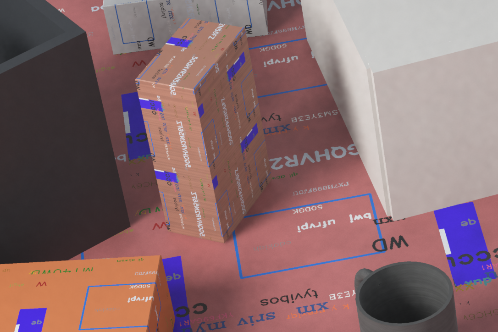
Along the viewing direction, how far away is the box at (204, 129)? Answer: The camera is separated from the box at (204, 129) by 2.06 meters.
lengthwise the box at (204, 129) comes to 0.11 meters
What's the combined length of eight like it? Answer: That would be 0.88 meters.
